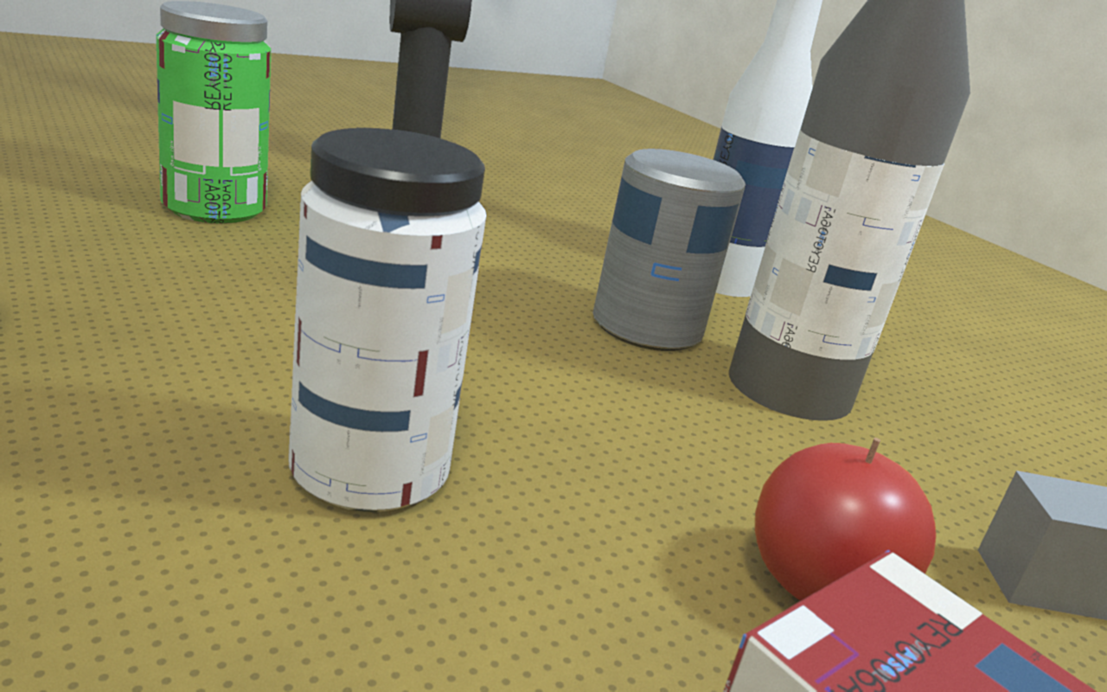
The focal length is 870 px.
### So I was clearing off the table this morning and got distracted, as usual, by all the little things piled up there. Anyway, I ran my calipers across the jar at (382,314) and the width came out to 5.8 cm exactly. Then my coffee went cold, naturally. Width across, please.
5.8 cm

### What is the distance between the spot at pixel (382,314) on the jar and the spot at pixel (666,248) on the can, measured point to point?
around 21.4 cm

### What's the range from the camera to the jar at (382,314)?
around 27.7 cm

